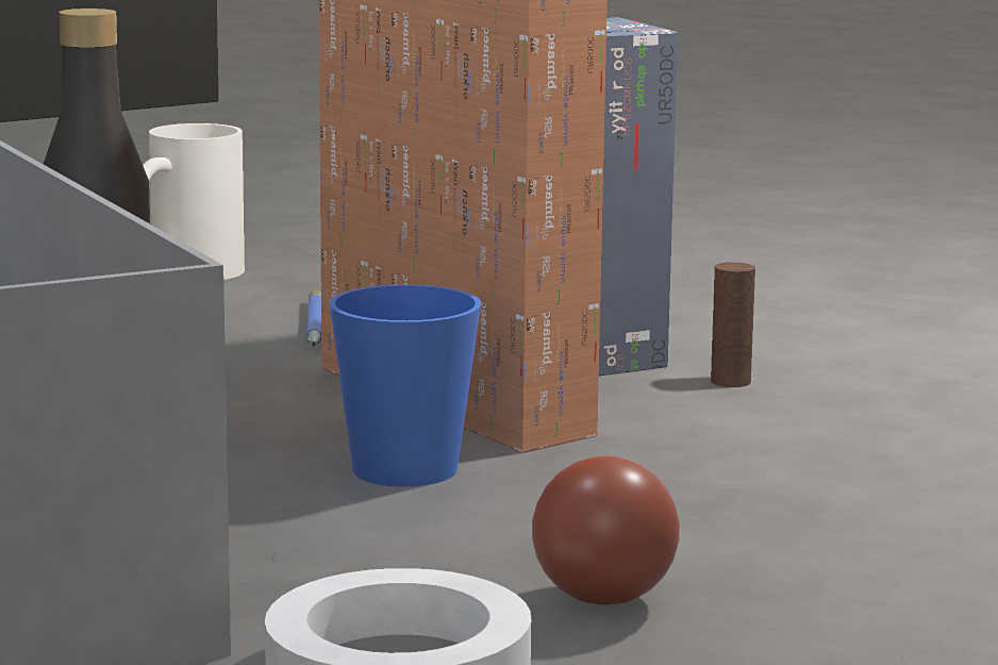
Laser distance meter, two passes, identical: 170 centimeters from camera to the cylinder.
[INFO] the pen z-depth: 183.9 centimeters
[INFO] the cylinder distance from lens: 170 centimeters
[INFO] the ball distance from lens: 123.3 centimeters
